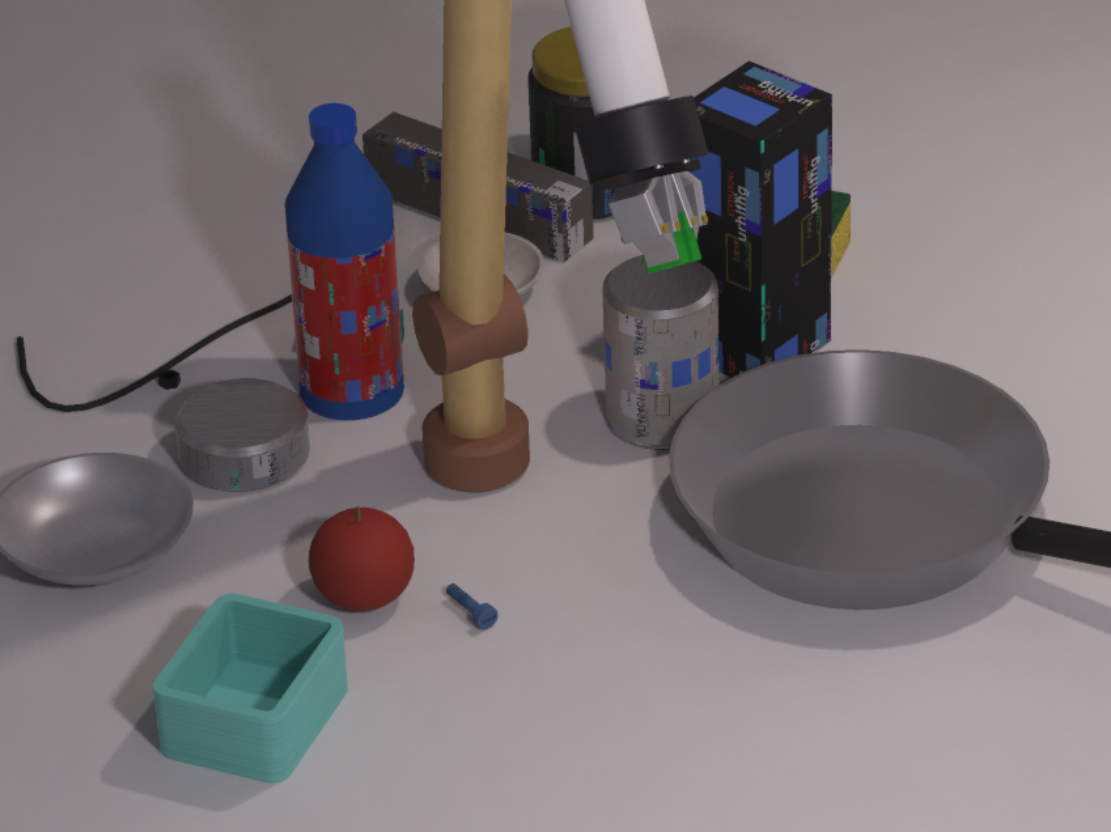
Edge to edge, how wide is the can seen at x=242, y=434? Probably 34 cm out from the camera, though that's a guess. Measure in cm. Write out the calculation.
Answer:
Depth ≈ 270.4 cm
Opposite edges: (177, 441), (308, 428)
Apparent size = √((308 − 177)² + (441 − 428)²) = 132 px
Focal length ≈ 4220 px
Physical size = depth × apparent size / focal length = 270.4 × 132 / 4220 = 8.5 cm
